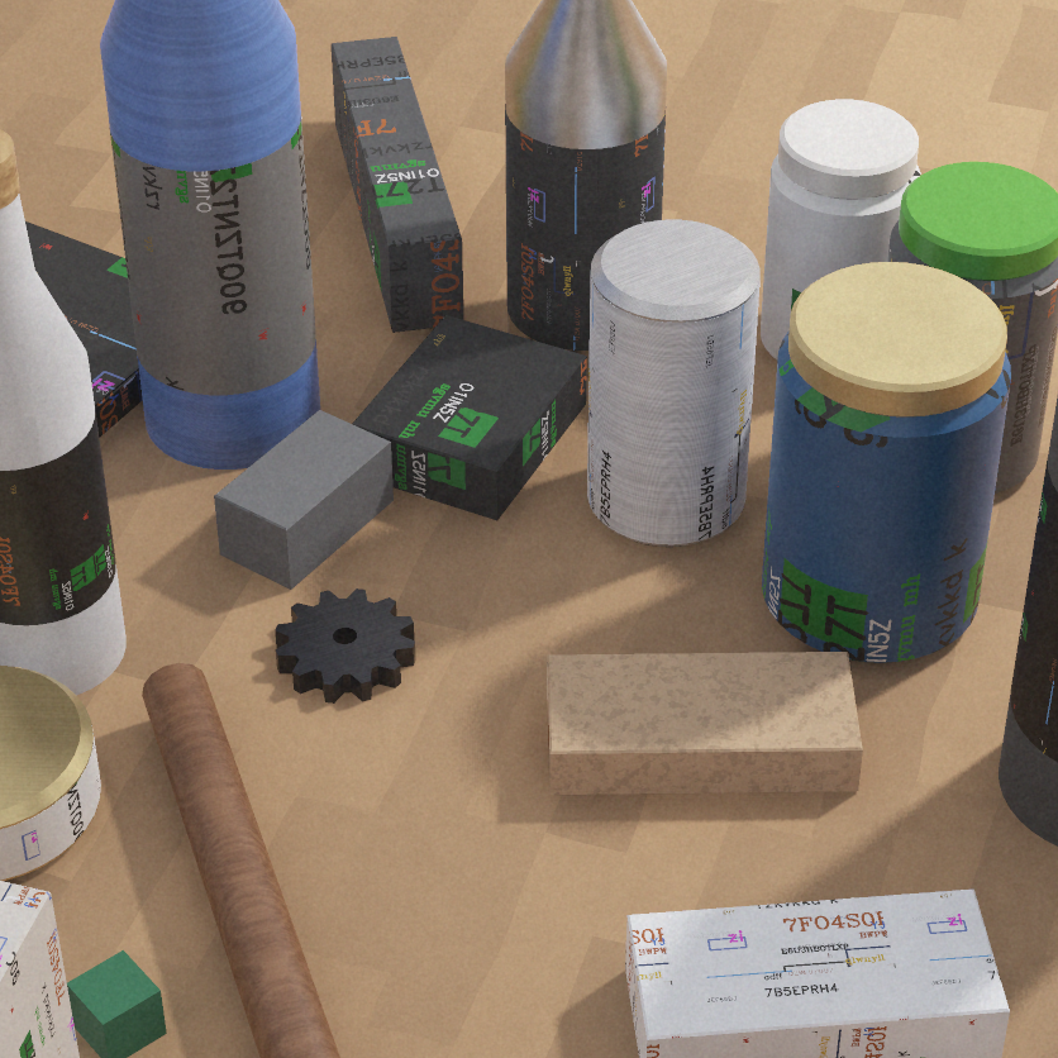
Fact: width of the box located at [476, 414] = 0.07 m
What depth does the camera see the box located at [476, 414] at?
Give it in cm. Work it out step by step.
Actual size ≈ 7.0 cm (as stated)
Endpoints: (407, 359), (542, 461)
Apparent size = sqrt((542 - 407)^2 + (461 - 359)^2) = 169 px
Focal length ≈ 2690 px
Depth = focal length * actual size / apparent size = 2690 * 7.0 / 169 = 111.4 cm
